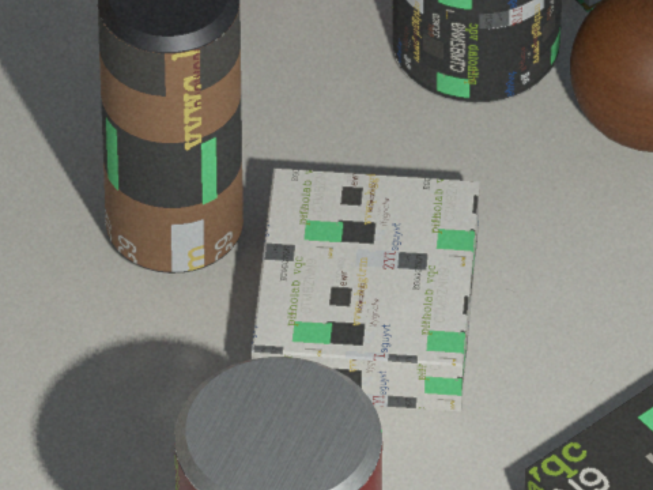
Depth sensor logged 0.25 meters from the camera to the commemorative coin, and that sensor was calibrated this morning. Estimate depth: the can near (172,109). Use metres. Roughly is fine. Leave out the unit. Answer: 2.5
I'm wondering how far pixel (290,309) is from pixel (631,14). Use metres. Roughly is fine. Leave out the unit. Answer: 0.2
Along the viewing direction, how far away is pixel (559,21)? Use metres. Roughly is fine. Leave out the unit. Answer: 2.6
